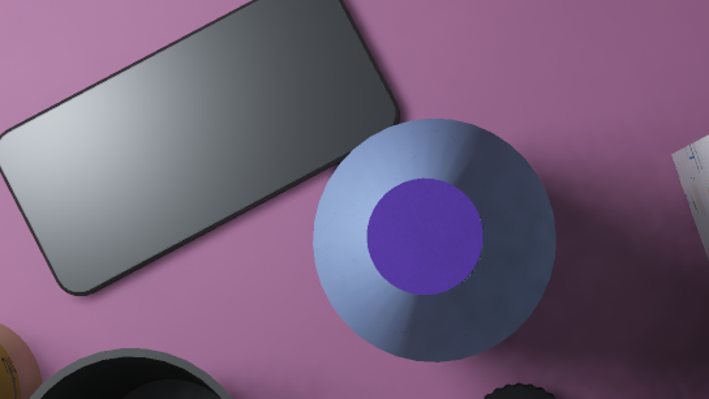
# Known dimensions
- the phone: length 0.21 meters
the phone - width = 0.1 meters.
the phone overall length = 0.21 meters.
